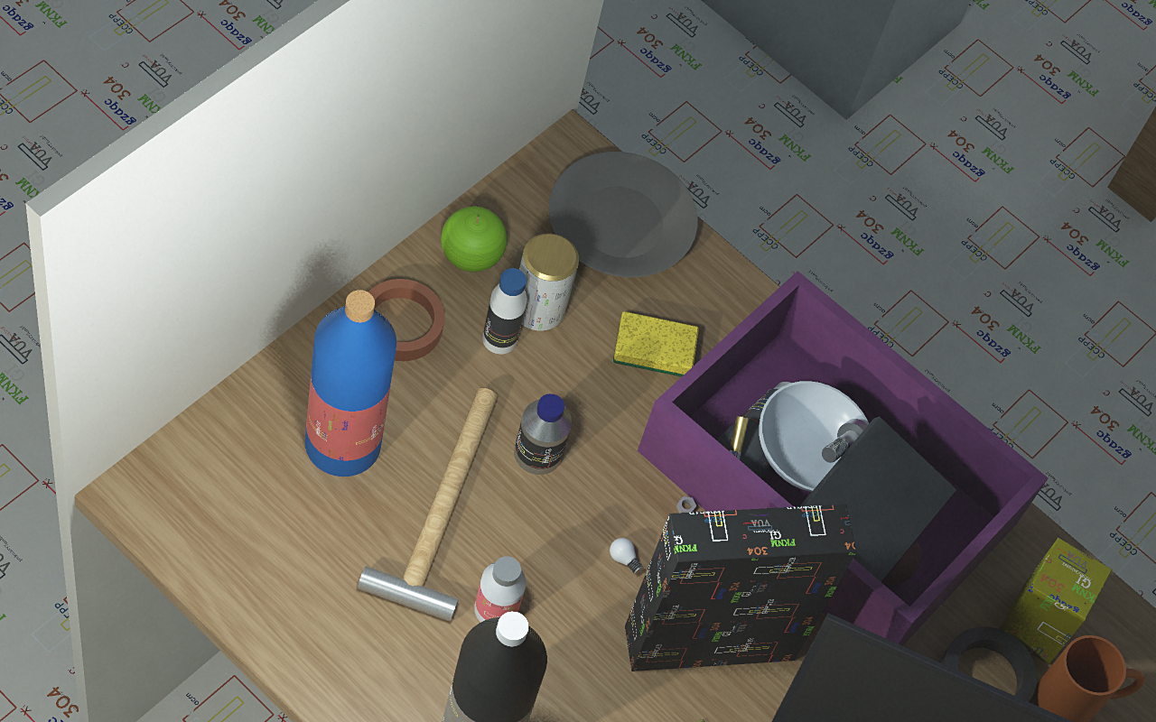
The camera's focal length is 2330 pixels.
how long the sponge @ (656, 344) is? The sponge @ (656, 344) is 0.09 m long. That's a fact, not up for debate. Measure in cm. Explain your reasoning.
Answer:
True size = 9.0 cm, as given
So the length is 9.0 cm.
